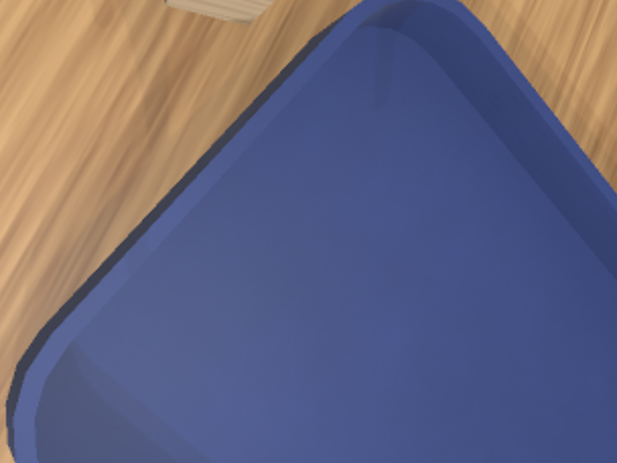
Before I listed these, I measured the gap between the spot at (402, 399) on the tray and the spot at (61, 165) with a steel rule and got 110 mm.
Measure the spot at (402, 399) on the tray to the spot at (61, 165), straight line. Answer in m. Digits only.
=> 0.11
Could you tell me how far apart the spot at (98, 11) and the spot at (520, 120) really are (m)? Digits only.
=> 0.12
